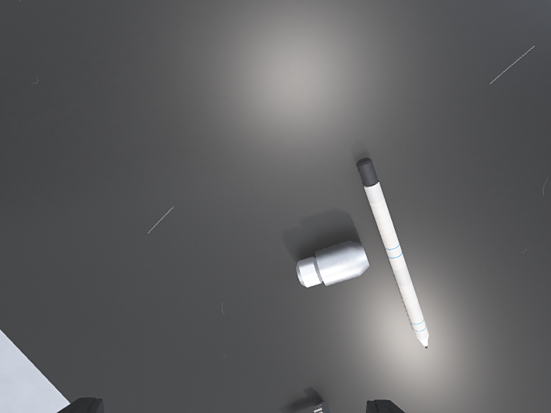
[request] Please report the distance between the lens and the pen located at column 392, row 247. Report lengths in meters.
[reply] ~0.242 meters
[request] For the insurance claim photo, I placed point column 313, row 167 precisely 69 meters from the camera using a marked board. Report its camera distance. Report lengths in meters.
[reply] It looks closer to 0.231 meters, so I'd double-check that 69 meters.
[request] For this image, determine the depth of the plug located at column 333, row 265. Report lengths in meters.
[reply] ~0.235 meters
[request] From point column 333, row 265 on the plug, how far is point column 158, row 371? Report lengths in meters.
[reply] ~0.163 meters
